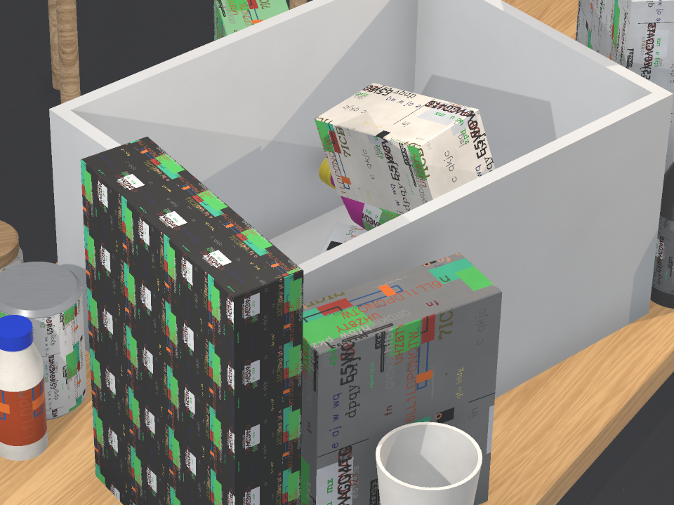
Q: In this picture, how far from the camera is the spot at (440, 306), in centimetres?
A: 181 centimeters
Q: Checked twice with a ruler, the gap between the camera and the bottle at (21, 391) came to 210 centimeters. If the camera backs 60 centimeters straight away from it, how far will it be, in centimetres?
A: 270 centimeters
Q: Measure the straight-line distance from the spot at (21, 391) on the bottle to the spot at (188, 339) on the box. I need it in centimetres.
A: 27 centimeters
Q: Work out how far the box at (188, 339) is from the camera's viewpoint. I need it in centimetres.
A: 188 centimeters
